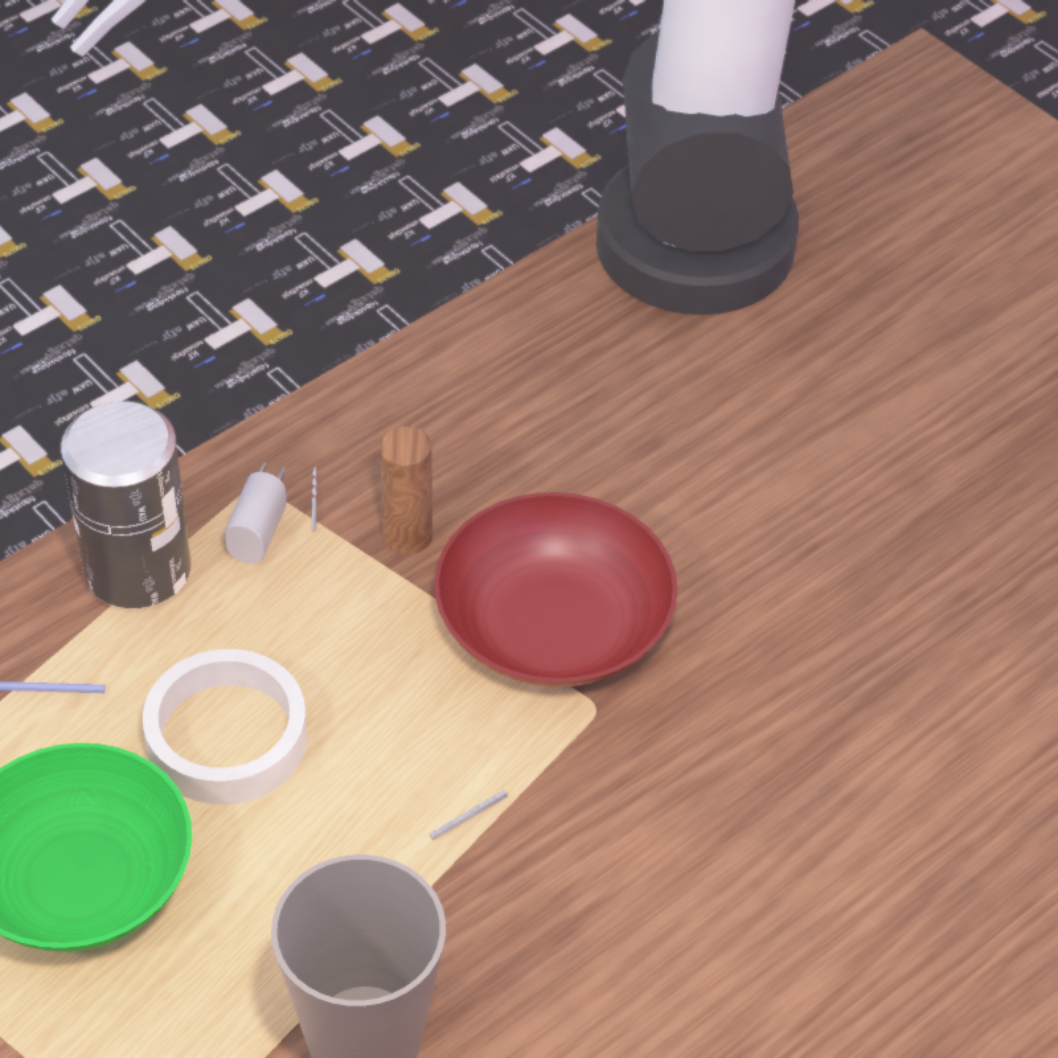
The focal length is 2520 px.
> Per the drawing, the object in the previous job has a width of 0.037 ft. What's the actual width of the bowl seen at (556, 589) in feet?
Around 0.5 ft across.
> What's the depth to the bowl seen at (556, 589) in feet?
5 ft, roughly.
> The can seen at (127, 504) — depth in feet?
Depth: 4.8 ft.
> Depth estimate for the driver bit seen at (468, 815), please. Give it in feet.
Close to 4.7 ft.
